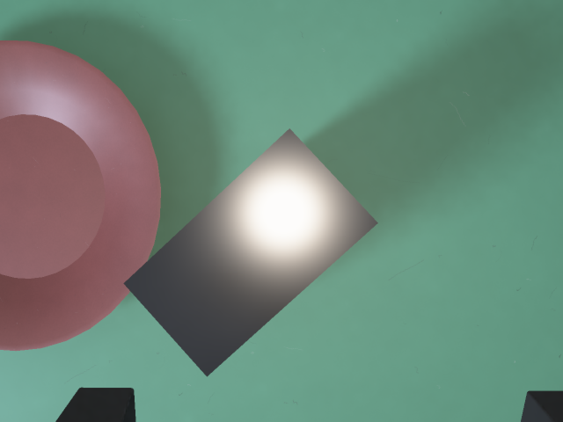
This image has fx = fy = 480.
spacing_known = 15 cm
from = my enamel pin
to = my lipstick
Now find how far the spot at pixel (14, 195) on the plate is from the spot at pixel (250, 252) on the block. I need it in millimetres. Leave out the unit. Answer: 153
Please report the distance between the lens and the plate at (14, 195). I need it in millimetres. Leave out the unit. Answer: 252
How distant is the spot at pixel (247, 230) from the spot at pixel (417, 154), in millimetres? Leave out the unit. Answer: 116
